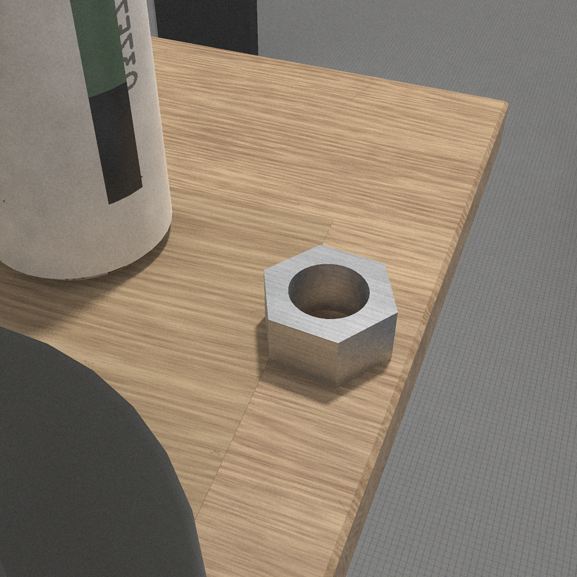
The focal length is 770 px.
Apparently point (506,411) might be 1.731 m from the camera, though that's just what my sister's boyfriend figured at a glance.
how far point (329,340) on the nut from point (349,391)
0.022 m
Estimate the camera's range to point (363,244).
0.285 m
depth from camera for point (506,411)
1.423 m
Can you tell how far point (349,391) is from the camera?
0.233 m
